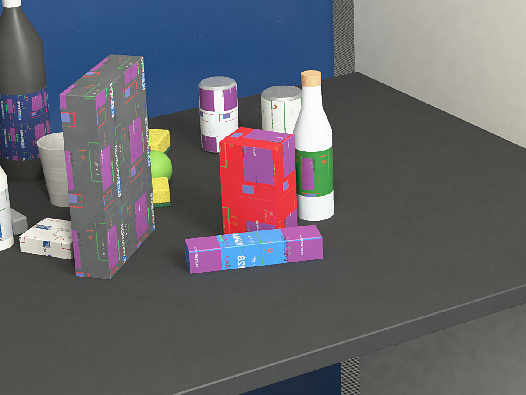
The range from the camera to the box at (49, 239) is 2.37 meters.
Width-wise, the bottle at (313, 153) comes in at 0.06 meters.
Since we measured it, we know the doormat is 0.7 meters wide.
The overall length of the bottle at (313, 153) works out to 0.24 meters.
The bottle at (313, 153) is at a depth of 2.41 meters.
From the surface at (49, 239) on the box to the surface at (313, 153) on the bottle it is 0.42 meters.
